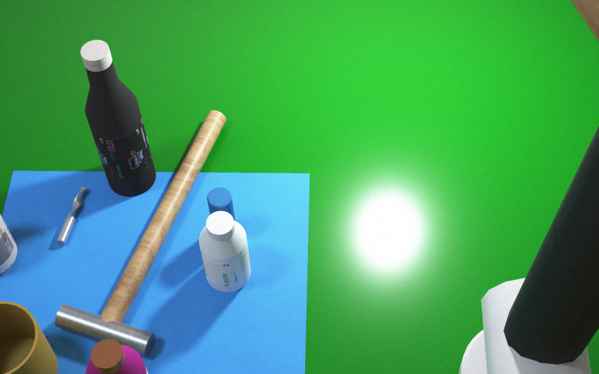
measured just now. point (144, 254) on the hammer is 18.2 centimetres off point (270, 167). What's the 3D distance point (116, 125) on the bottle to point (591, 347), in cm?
Straight line: 52.6 centimetres.

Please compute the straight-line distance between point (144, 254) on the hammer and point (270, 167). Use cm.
The answer is 18.2 centimetres.

